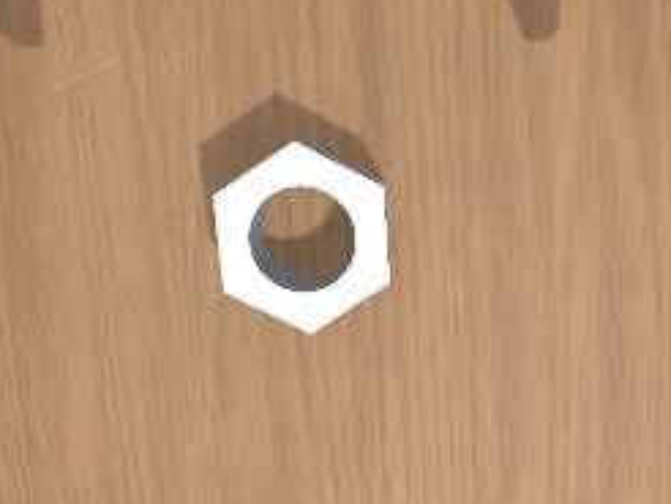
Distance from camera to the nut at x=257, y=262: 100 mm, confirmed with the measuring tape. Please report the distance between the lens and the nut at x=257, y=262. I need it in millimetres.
100
